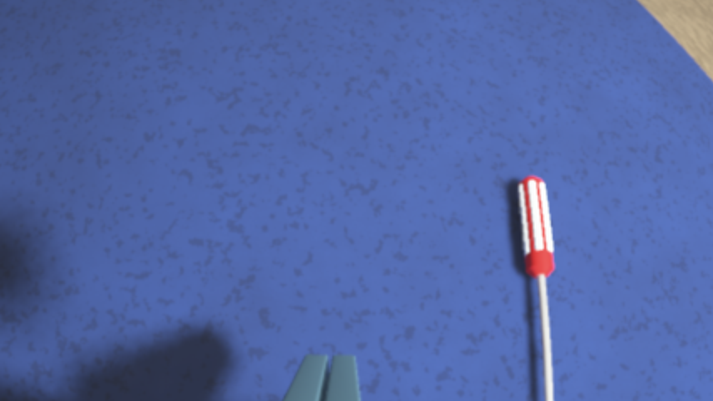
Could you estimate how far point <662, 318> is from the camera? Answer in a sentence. Point <662, 318> sits 19.7 cm from the camera.
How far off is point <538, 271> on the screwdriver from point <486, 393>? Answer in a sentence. The vector from point <538, 271> on the screwdriver to point <486, 393> has a length of 5.5 cm.
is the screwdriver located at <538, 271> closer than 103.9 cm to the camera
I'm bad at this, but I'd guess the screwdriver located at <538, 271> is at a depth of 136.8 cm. Yep
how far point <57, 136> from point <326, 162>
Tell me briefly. Straight-line distance, point <57, 136> to point <326, 162>: 13.9 cm.
